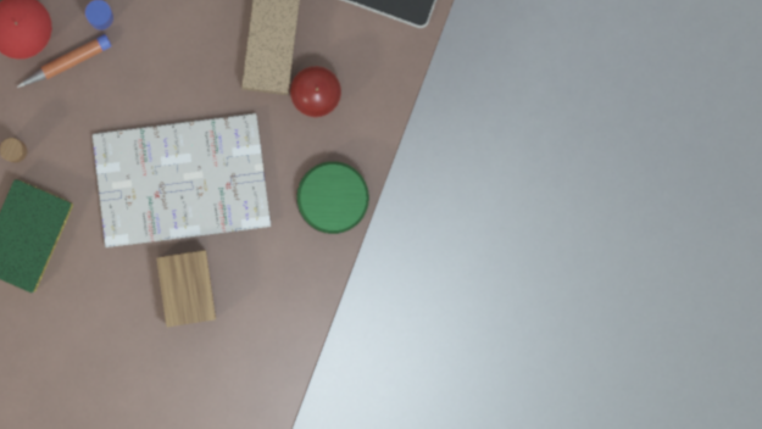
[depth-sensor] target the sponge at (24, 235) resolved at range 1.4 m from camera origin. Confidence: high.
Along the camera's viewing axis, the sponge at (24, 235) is 1.4 m out.
